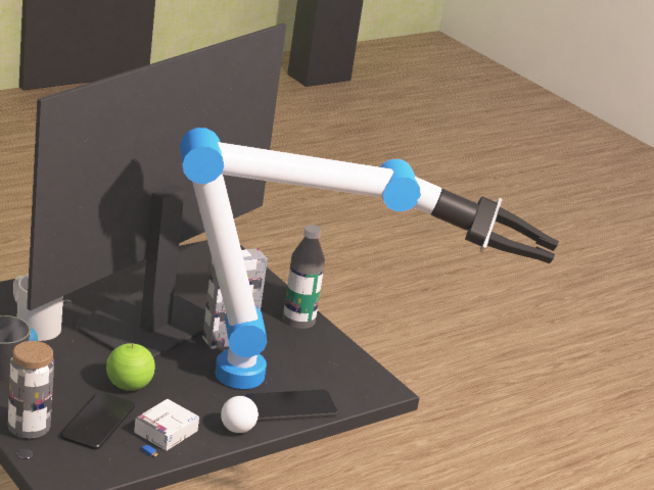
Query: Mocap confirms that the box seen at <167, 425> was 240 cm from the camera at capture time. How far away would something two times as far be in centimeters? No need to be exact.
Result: 480 cm
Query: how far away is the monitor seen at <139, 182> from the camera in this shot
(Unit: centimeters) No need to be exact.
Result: 252 cm
